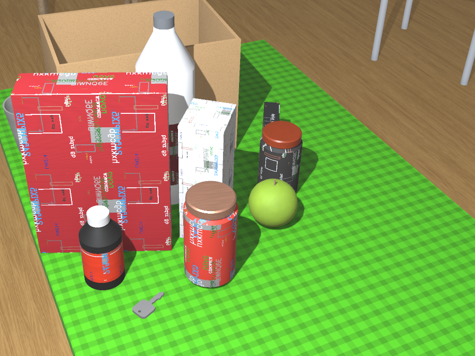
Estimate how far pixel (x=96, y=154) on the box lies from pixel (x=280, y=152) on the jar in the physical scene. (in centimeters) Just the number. 30.1
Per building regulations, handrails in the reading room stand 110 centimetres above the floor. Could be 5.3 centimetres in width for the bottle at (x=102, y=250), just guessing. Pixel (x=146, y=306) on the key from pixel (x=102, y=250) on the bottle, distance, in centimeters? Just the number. 9.9
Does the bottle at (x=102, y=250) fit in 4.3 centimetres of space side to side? Nope
